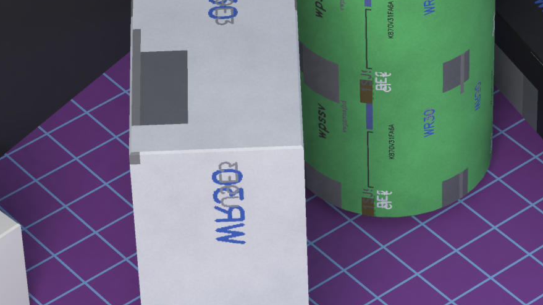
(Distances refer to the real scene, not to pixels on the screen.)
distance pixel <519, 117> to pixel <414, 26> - 0.14 m
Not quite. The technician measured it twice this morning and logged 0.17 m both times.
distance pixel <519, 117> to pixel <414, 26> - 0.17 m
